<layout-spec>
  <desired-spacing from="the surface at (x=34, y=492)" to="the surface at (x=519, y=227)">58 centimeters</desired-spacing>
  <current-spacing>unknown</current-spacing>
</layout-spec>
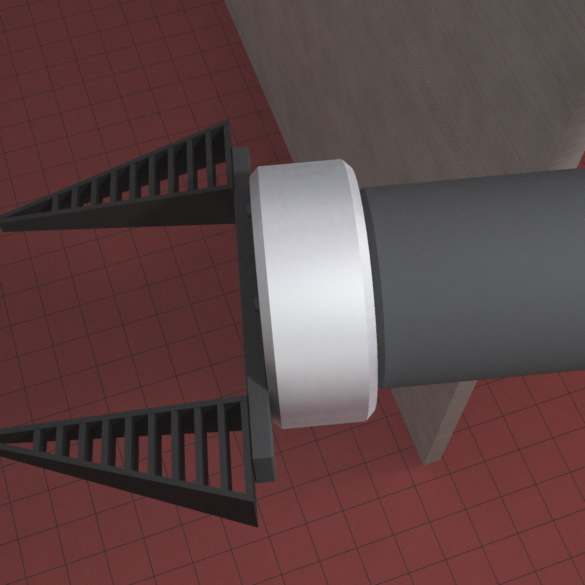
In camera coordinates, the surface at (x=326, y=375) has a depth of 26 centimeters.
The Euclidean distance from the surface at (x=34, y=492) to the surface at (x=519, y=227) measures 86 centimeters.
